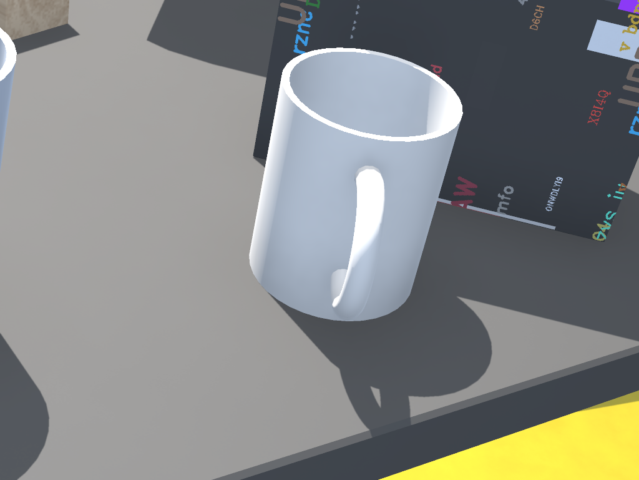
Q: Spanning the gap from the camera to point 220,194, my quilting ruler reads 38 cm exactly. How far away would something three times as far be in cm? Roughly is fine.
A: 114 cm
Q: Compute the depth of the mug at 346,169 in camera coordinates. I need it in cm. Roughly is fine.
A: 31 cm
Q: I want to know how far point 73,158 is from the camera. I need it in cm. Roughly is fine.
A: 38 cm
